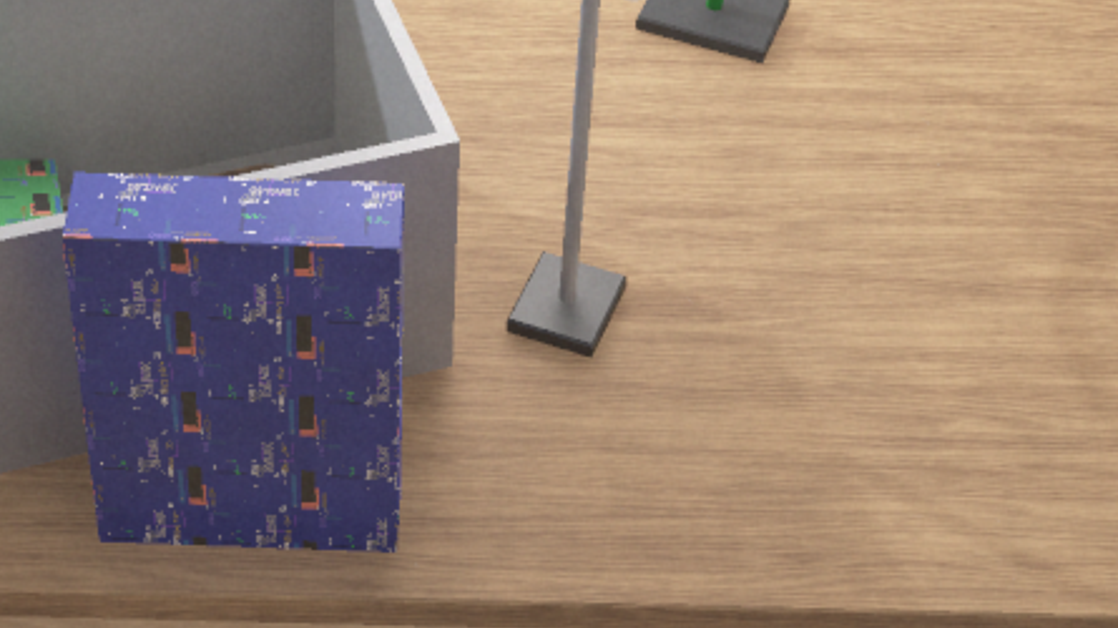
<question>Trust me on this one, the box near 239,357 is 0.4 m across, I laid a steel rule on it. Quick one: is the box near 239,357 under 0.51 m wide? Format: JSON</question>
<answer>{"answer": true}</answer>
